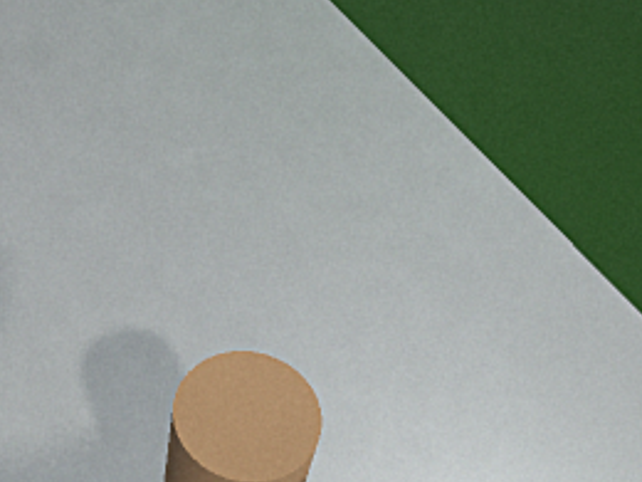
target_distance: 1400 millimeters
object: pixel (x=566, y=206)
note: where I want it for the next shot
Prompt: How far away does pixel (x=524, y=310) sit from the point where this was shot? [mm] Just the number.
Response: 327

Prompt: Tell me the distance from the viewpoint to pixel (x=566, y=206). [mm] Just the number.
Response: 1954

